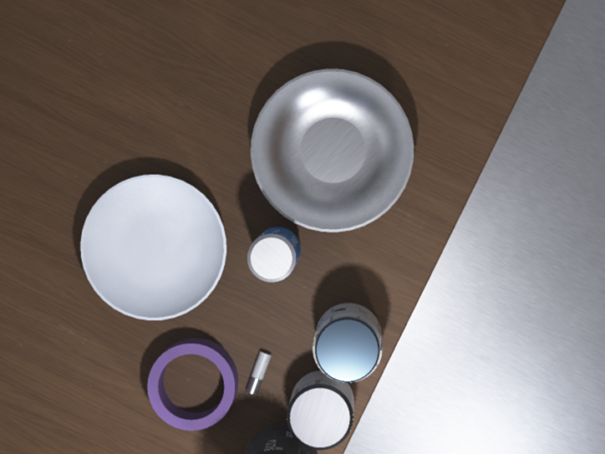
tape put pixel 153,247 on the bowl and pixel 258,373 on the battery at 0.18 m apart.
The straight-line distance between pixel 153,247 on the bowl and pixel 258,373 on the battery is 0.18 m.
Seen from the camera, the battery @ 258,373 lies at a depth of 1.73 m.
